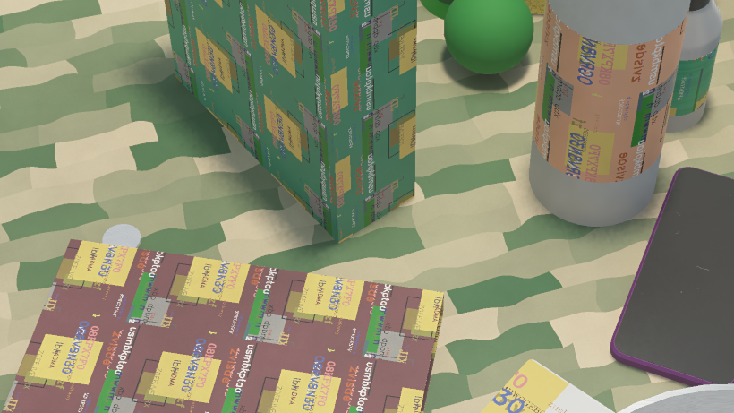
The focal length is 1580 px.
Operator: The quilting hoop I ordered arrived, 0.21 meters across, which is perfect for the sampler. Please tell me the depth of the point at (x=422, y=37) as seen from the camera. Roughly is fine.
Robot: About 1.03 meters
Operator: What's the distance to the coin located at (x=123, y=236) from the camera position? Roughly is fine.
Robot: About 0.92 meters
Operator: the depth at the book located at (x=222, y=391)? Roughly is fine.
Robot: About 0.83 meters
